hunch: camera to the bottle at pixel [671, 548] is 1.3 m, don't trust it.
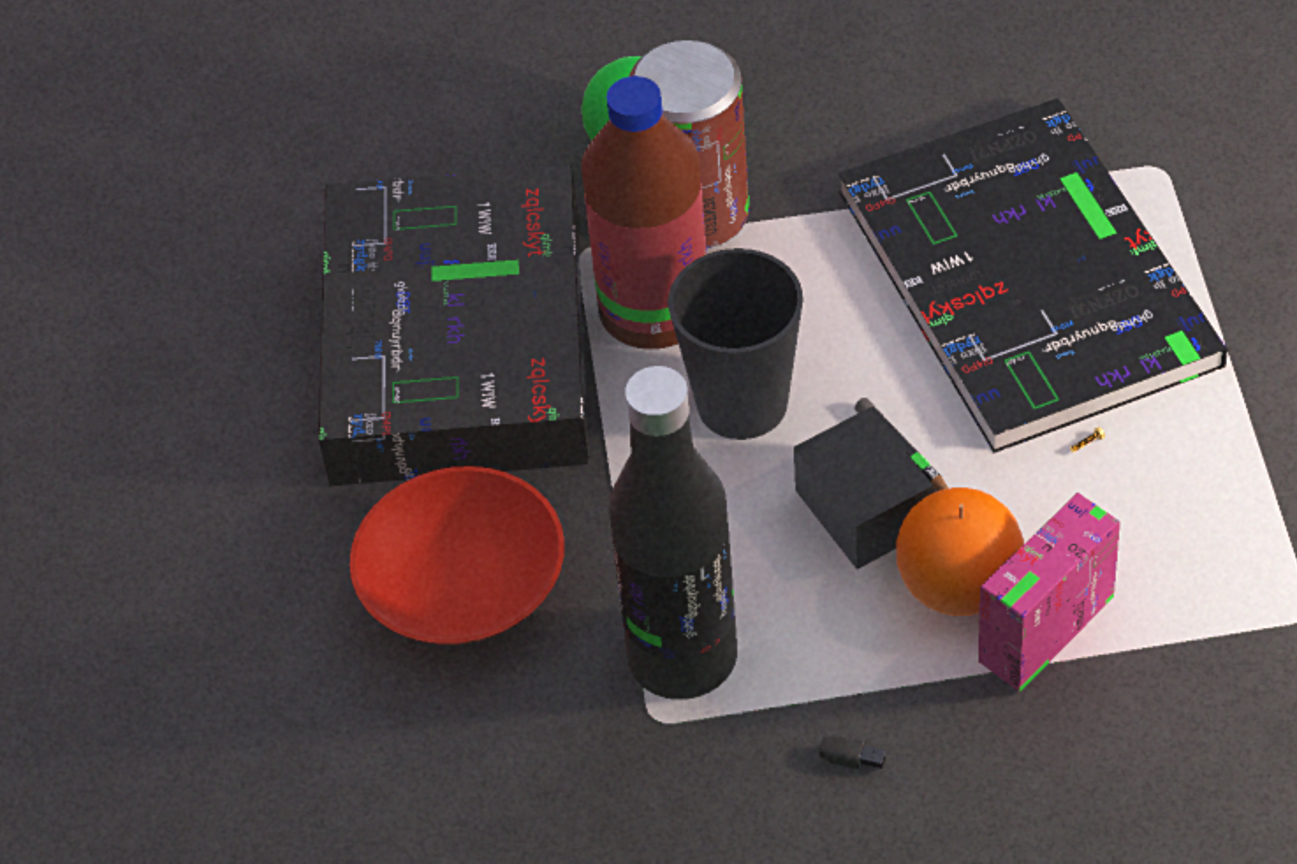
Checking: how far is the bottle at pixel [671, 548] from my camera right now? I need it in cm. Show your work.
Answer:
True size ≈ 5.8 cm
Edge pixels: (613, 537), (727, 528)
Size in pixels = √((727 - 613)² + (537 - 528)²) = 114 px
Focal length ≈ 3100 px
Depth = focal length × true size / size in pixels = 3100 × 5.8 / 114 = 157.7 cm
